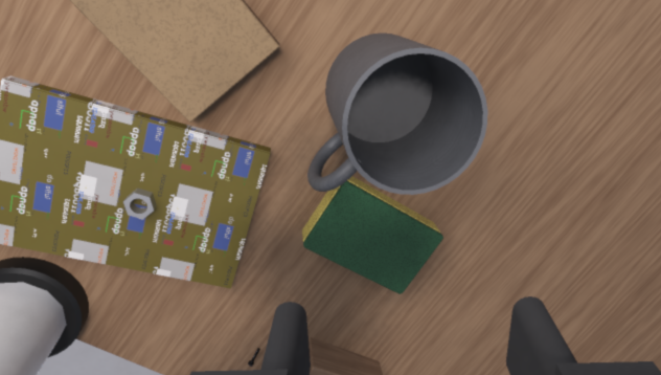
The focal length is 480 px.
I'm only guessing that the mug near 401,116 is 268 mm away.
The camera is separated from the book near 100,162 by 372 mm.
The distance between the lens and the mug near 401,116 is 391 mm.
